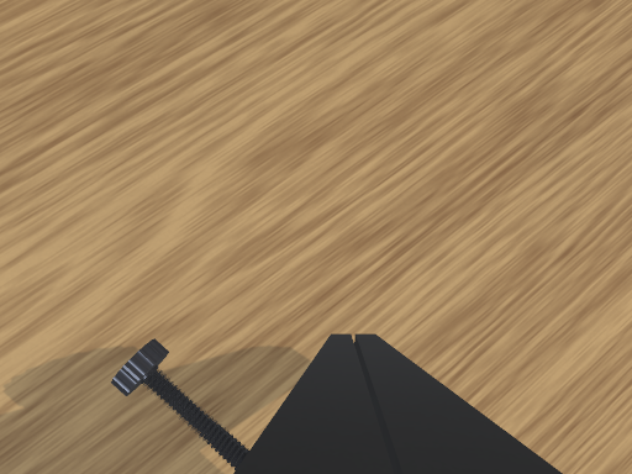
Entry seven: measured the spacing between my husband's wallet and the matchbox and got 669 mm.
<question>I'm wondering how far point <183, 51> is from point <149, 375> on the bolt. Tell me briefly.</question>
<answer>Straight line: 79 mm.</answer>
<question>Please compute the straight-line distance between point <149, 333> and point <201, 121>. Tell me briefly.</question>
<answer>approx 52 mm</answer>
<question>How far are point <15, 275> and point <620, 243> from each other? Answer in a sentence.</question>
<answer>It comes to 150 mm.</answer>
